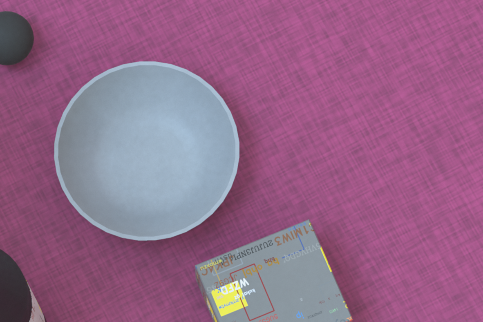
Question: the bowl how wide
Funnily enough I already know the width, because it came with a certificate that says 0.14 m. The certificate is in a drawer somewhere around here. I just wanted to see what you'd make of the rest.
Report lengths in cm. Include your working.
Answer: True span = 14.0 cm (as stated)
No estimate is needed, so the answer is 14.0 cm.
